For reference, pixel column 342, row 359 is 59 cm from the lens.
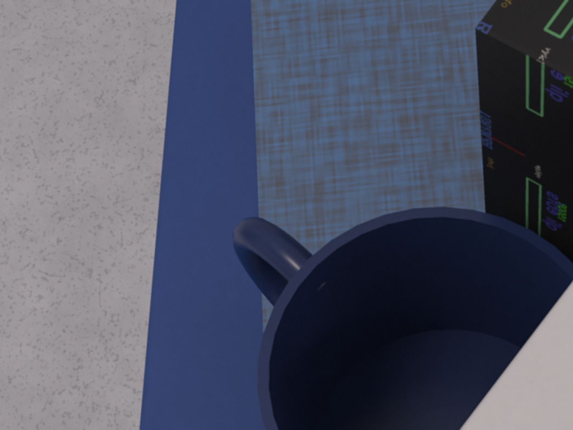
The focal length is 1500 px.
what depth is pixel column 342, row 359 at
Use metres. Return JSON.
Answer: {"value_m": 0.59}
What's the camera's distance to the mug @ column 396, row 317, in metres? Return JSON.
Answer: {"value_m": 0.587}
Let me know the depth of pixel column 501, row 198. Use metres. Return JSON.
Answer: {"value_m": 0.508}
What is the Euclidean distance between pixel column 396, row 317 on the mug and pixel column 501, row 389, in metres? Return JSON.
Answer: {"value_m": 0.345}
